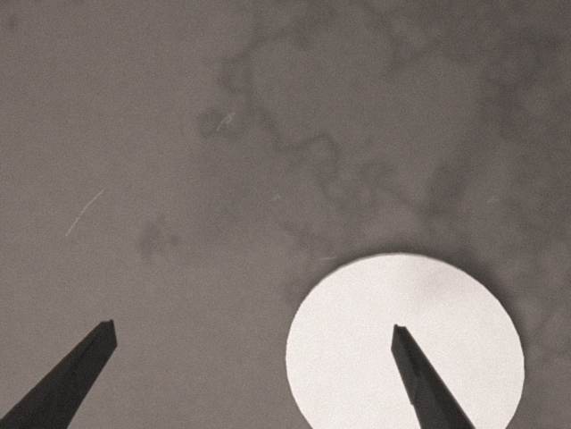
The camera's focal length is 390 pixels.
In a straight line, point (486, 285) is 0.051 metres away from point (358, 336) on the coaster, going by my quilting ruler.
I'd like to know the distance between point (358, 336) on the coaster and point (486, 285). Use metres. It comes to 0.051 metres.
